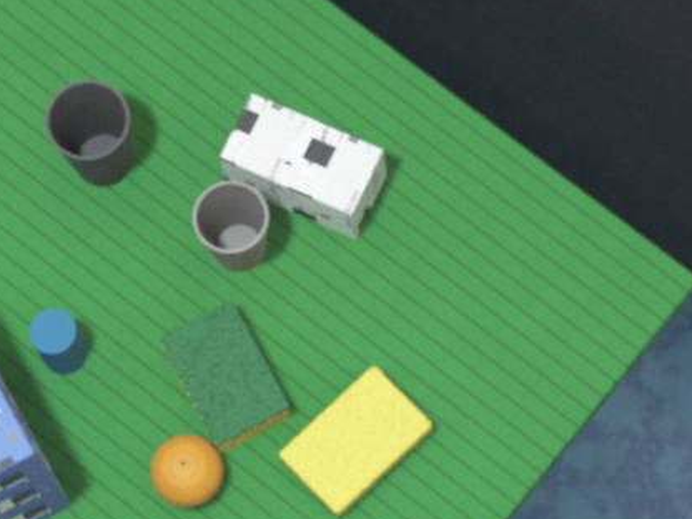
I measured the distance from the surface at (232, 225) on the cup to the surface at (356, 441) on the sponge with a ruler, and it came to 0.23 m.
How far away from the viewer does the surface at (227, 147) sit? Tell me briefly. 2.54 m from the camera.
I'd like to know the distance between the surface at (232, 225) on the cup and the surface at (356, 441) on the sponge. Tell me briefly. Straight line: 0.23 m.
